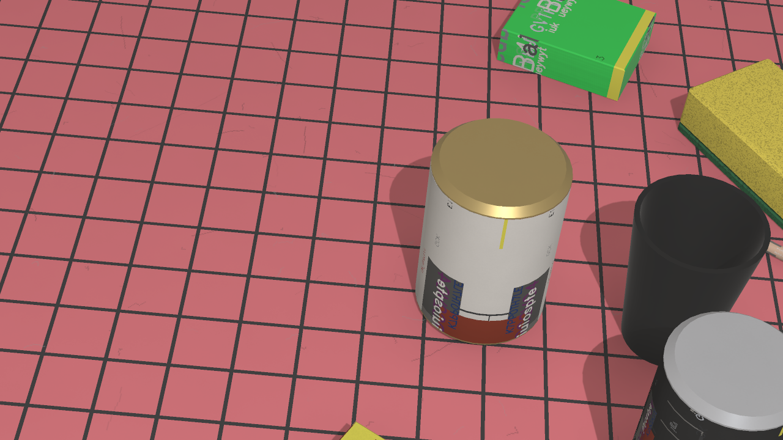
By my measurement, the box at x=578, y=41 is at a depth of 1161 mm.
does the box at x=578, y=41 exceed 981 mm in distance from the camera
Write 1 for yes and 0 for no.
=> 1
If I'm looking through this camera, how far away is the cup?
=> about 964 mm
